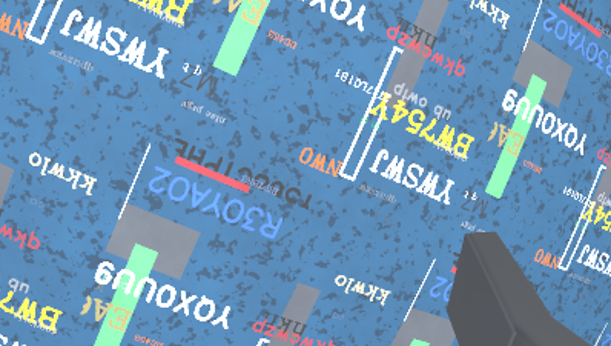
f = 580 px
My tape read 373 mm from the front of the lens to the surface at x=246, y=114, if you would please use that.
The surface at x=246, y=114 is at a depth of 373 mm.
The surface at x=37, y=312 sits 360 mm from the camera.
